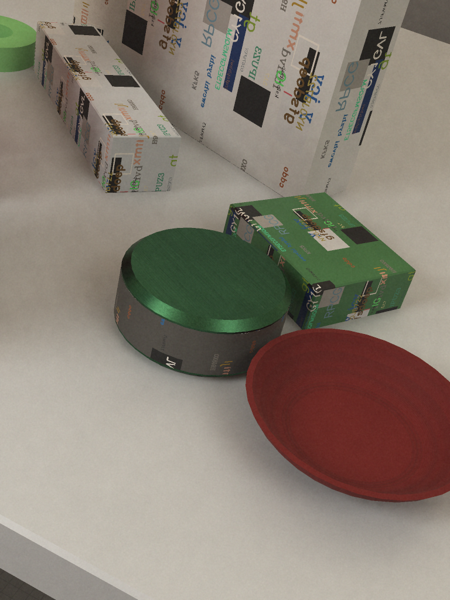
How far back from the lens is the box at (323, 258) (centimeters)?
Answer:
45.2cm
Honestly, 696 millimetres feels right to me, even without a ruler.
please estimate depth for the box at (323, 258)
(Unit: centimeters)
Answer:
45.2cm
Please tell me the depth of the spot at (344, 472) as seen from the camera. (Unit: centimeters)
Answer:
35.9cm
